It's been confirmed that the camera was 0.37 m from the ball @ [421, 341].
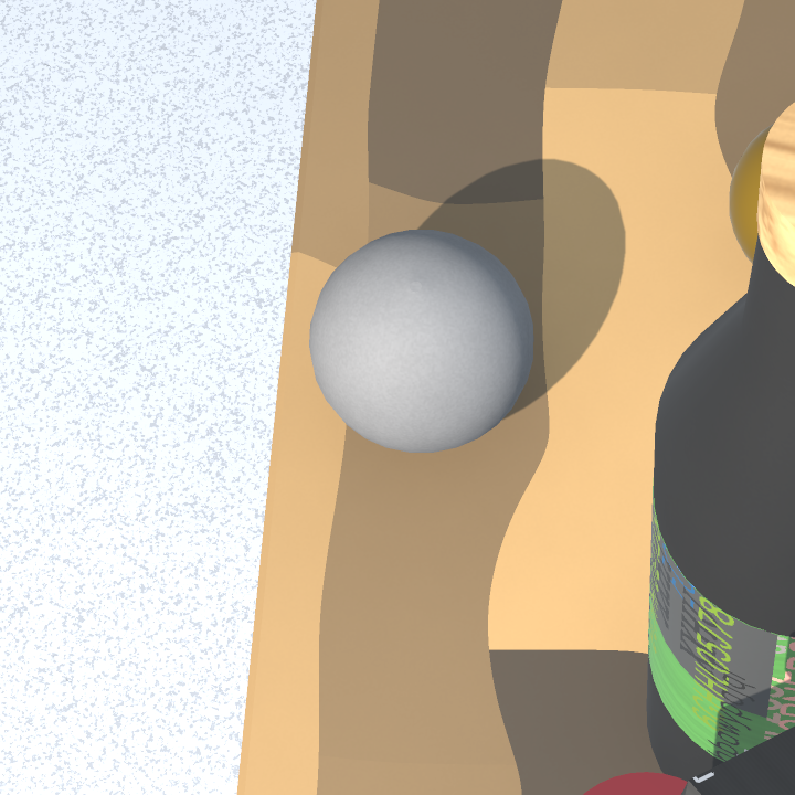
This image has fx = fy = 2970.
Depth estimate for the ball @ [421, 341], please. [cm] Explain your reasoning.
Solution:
Distance ≈ 37.0 cm (given)
There's nothing to calculate: the depth is 37.0 cm.
